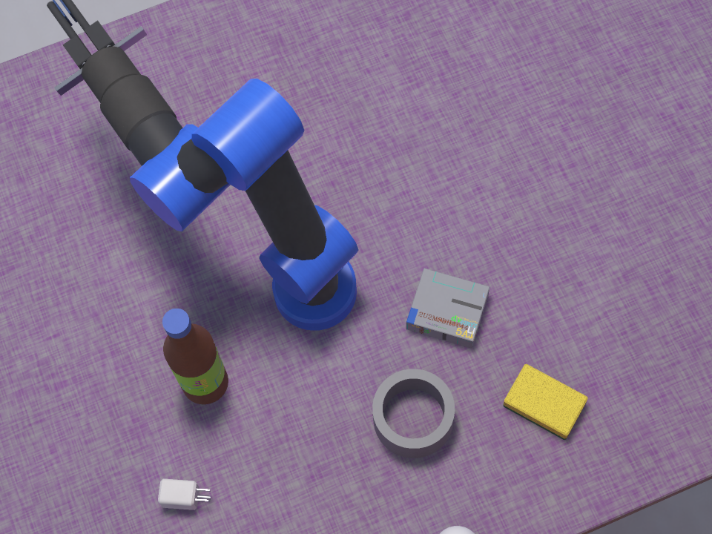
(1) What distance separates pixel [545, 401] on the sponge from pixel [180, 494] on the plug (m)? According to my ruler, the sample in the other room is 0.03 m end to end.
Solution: ~0.46 m
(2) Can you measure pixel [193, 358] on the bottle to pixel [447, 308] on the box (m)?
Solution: ~0.34 m
